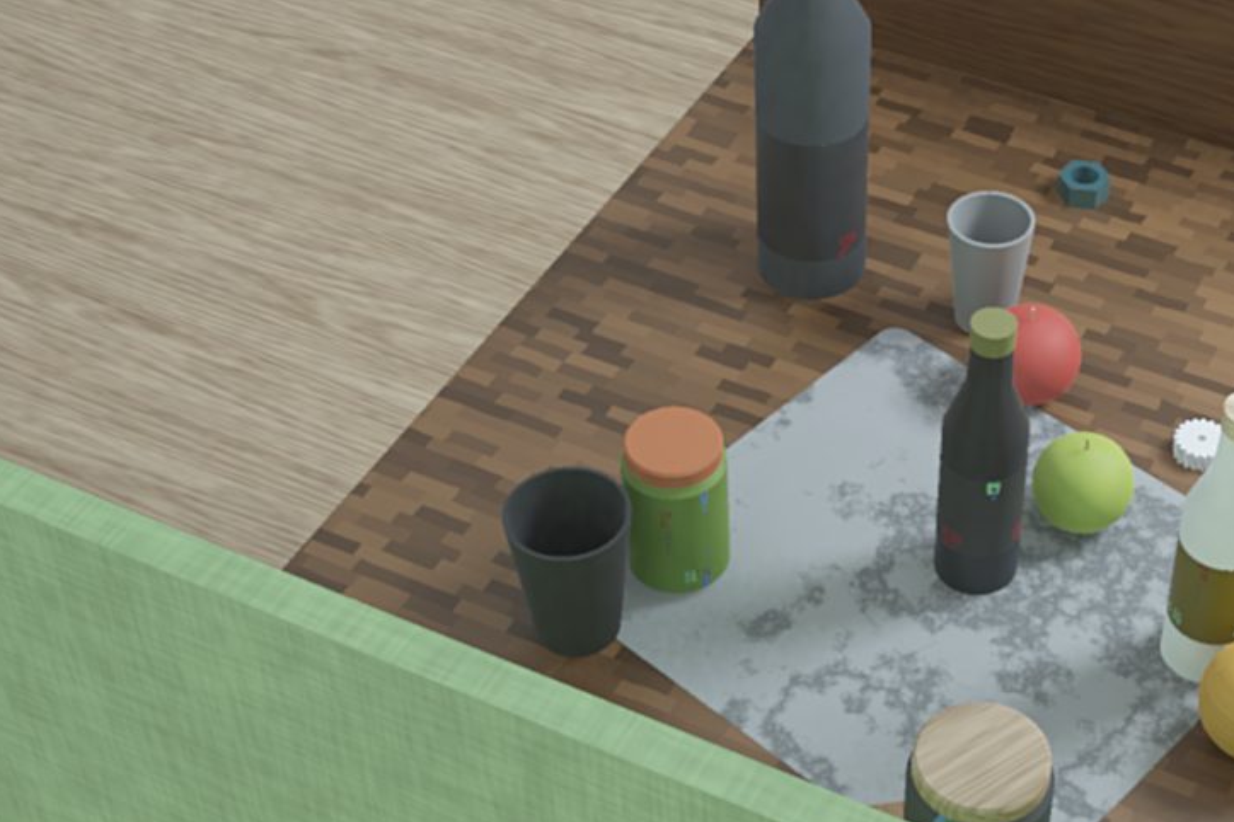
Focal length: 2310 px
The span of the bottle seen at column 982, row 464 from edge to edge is 0.06m.
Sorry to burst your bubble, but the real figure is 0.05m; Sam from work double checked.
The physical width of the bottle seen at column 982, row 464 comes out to 0.05m.
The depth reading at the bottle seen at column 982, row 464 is 1.32m.
